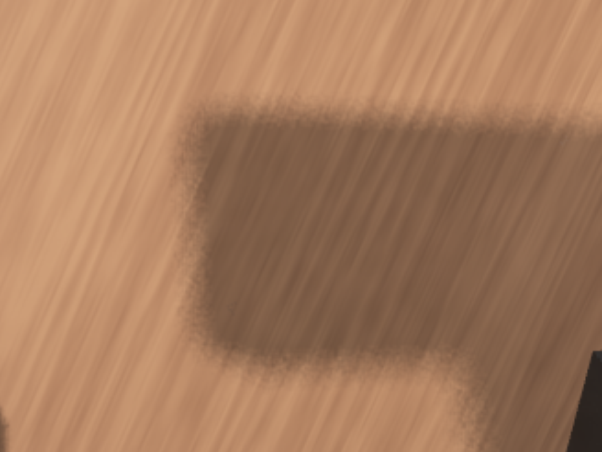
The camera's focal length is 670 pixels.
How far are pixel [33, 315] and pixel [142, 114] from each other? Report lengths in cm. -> ~3.2 centimetres
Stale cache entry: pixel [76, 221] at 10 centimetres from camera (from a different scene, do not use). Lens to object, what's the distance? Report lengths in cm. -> ~9.1 centimetres
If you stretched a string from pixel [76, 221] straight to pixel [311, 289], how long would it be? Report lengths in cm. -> ~3.6 centimetres
